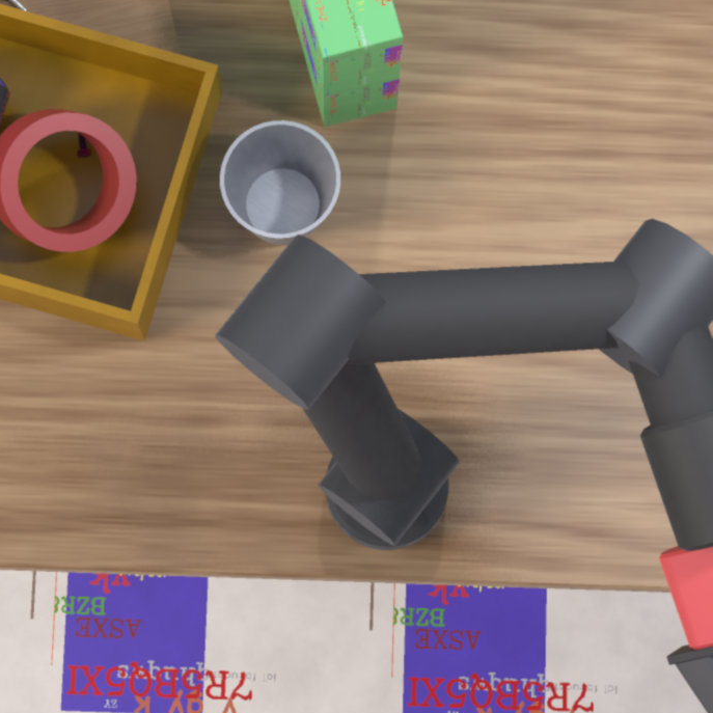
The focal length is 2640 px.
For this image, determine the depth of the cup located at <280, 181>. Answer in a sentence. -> In camera coordinates, the cup located at <280, 181> has a depth of 6.5 ft.
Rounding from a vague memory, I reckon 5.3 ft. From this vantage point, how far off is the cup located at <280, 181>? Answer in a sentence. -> Measured from the camera, the cup located at <280, 181> is 6.5 ft away.
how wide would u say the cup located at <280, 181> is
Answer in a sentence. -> Width-wise, the cup located at <280, 181> comes in at 0.3 ft.
